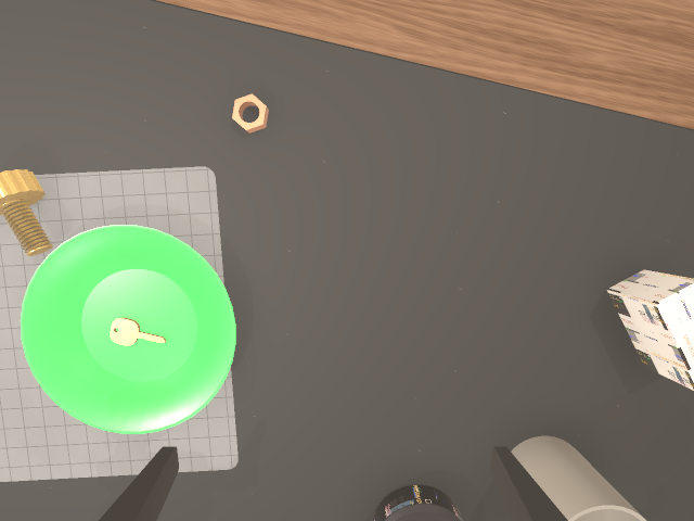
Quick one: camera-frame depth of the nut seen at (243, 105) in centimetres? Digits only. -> 36
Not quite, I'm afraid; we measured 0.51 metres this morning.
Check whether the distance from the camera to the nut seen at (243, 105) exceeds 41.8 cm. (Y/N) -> Y
